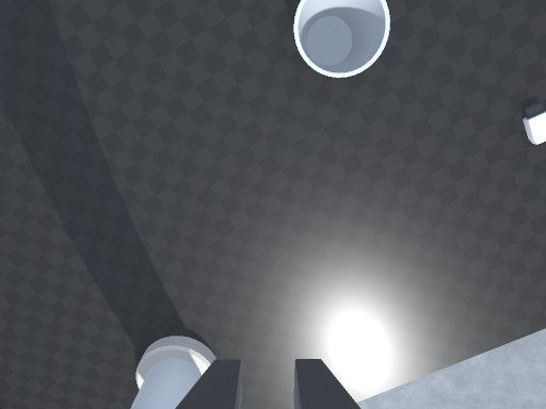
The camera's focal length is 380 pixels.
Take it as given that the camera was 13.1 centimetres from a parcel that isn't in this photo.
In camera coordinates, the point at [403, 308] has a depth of 40.4 centimetres.
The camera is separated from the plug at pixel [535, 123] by 33.7 centimetres.
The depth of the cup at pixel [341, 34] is 32.6 centimetres.
